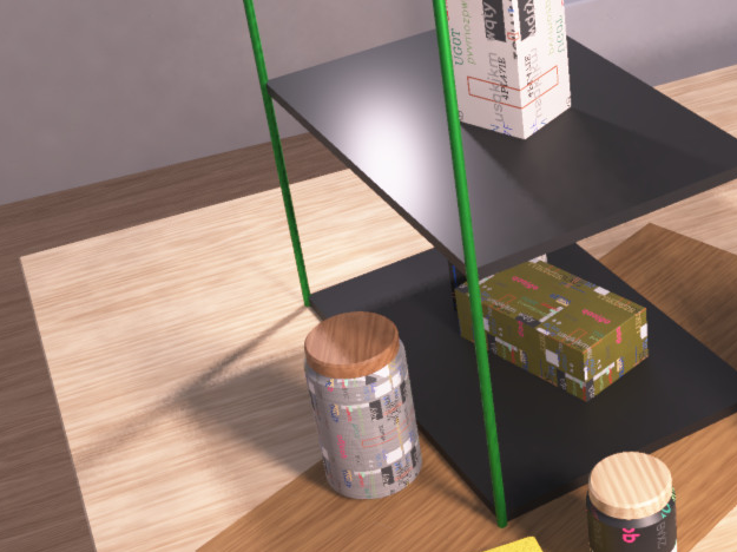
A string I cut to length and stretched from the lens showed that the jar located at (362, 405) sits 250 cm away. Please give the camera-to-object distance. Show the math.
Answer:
Depth ≈ 250.0 cm (from the question)
Answer: 250.0 cm
